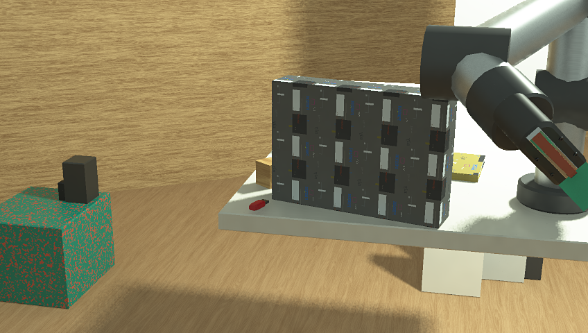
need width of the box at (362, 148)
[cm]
About 28.4cm
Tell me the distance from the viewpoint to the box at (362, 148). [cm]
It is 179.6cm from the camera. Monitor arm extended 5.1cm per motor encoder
179.6cm
